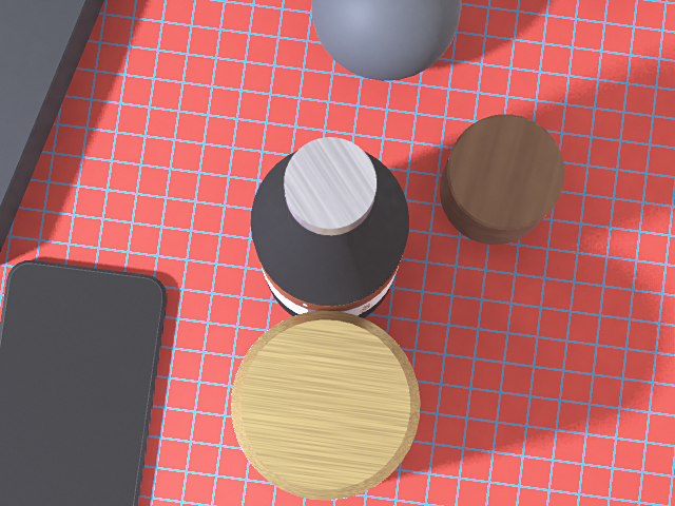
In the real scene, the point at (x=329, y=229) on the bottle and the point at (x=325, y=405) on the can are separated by 0.131 metres, point to point.
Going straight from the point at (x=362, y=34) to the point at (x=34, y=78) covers 0.147 metres.
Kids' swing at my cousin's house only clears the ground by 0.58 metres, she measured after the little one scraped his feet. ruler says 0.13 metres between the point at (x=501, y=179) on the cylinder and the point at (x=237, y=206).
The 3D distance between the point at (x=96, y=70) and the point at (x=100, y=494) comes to 0.199 metres.
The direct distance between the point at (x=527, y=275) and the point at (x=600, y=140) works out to 0.073 metres.
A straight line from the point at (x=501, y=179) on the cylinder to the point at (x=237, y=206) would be 0.13 metres long.
